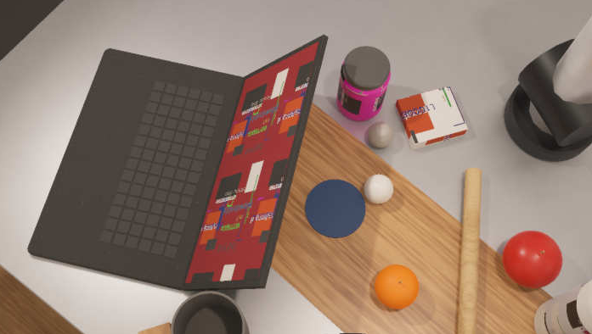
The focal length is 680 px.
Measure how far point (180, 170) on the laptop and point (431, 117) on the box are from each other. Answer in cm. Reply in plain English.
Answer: About 38.7cm, straight-line.
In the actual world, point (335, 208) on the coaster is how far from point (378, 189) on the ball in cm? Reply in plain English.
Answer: 7.3cm
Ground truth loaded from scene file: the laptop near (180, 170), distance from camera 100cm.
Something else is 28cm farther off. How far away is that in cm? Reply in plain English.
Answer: That comes to 128cm.
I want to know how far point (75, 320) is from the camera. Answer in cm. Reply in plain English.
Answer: Depth: 93.7cm.
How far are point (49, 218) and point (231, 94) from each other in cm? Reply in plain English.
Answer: It comes to 32.1cm.
